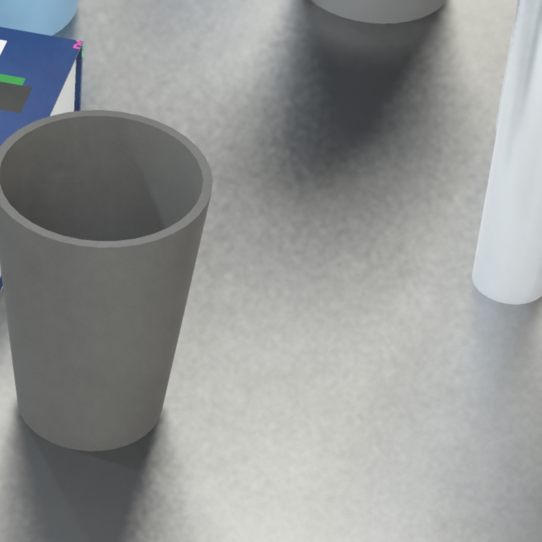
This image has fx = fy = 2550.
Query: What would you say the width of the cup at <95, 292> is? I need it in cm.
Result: 6 centimeters
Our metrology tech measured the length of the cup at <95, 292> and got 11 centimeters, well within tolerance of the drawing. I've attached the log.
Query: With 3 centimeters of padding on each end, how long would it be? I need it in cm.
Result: 17 centimeters
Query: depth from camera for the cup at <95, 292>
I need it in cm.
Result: 78.1 centimeters
